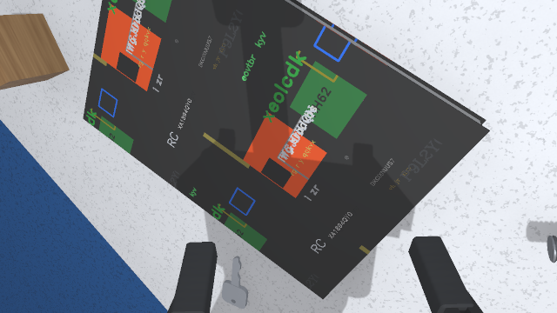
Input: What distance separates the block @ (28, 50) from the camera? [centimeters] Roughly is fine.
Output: 23 centimeters
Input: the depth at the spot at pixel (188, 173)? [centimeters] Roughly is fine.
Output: 22 centimeters
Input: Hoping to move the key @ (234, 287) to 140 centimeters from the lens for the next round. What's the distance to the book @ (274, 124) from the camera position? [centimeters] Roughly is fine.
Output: 18 centimeters
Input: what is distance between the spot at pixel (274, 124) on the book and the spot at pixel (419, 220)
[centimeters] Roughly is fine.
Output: 9 centimeters
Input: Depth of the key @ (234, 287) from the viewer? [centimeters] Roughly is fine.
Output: 26 centimeters
